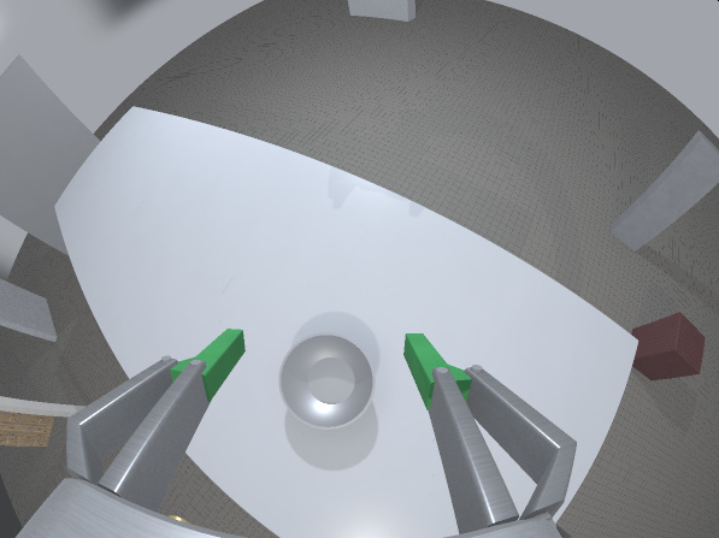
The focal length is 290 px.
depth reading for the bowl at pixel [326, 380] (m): 0.325
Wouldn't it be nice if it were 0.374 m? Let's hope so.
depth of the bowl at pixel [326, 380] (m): 0.325
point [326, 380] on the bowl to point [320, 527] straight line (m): 0.204
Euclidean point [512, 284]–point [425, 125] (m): 1.383
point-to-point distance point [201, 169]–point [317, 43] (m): 2.4
